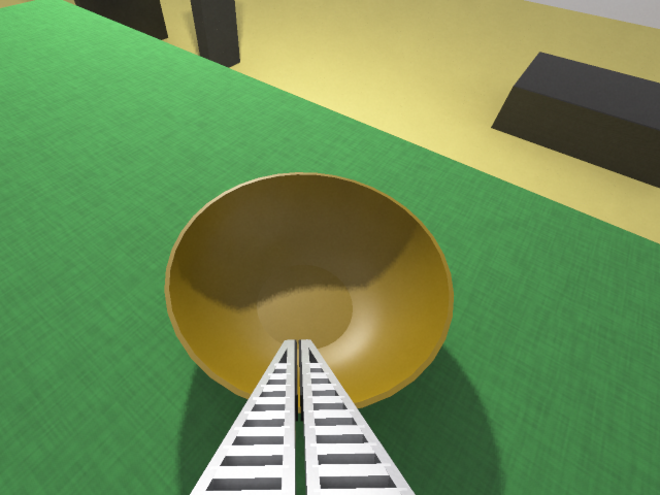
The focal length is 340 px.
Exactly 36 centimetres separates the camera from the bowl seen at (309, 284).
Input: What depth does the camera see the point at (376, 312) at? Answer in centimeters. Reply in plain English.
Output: 34 centimetres.
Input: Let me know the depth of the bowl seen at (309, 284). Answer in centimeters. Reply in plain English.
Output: Depth: 36 centimetres.
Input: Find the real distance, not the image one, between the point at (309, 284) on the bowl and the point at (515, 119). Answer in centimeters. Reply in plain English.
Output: Straight line: 240.2 centimetres.
